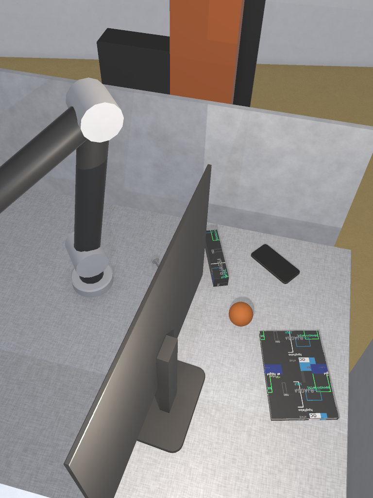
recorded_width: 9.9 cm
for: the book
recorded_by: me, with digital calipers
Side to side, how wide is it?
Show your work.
Actual size = 9.9 cm (given)
Answer: 9.9 cm
